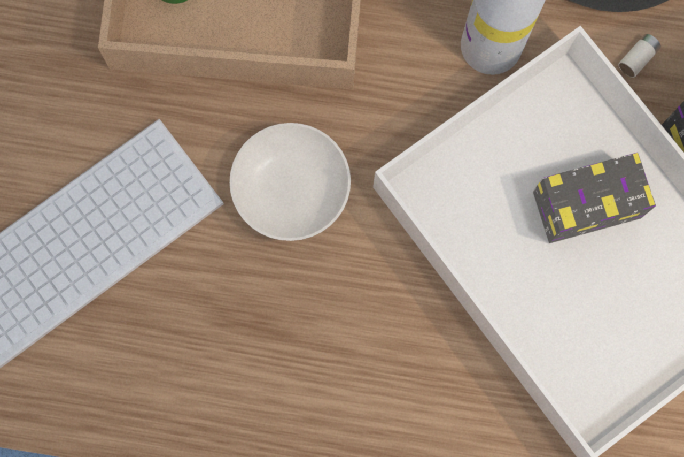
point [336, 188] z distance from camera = 1.42 meters.
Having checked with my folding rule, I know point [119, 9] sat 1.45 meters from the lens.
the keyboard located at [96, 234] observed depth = 1.41 meters.
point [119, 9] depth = 1.45 meters.
